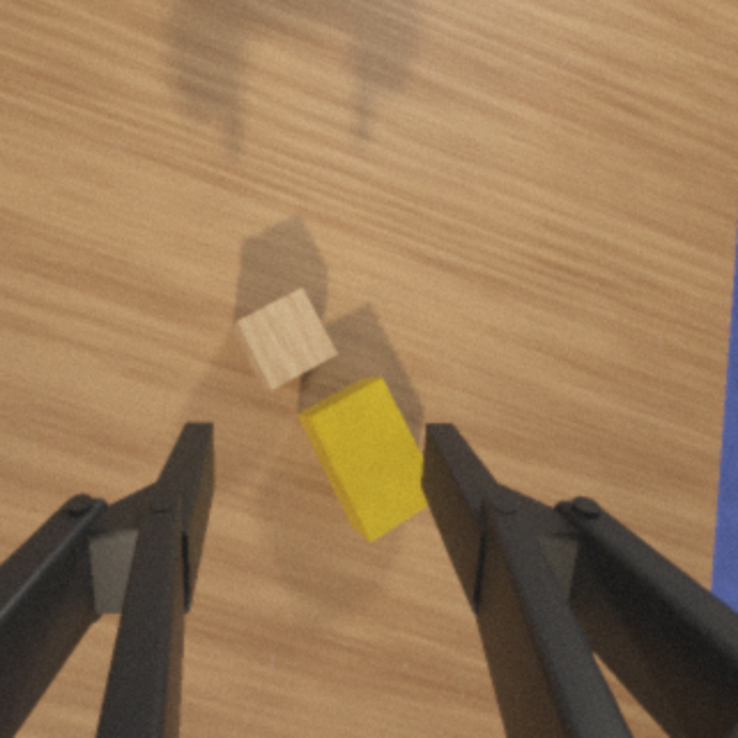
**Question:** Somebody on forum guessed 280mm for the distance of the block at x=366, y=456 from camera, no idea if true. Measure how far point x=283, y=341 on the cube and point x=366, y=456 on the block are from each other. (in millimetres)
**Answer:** Somewhere around 56mm.

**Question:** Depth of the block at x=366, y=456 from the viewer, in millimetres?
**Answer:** Around 219mm.

